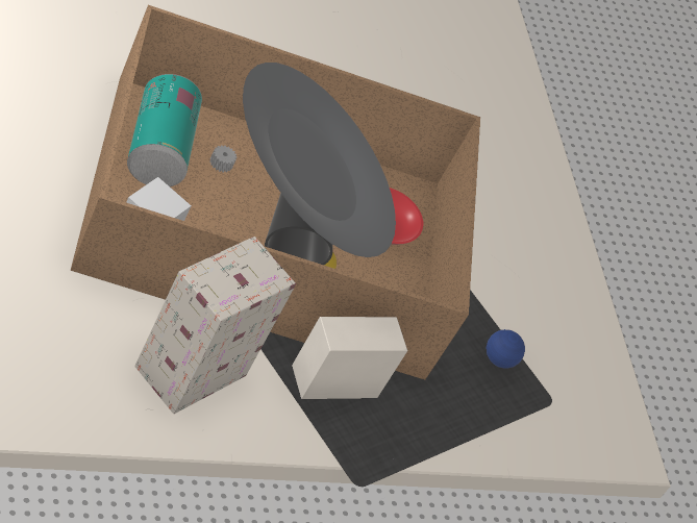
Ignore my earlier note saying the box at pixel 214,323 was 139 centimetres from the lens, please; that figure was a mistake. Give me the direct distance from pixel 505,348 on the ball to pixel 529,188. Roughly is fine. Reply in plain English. Around 30 centimetres.
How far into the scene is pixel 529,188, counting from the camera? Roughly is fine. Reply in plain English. Its depth is about 228 centimetres.
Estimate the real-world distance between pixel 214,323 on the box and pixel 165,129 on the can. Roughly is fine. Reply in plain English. ~33 centimetres
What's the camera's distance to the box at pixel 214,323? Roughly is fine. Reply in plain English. 177 centimetres.
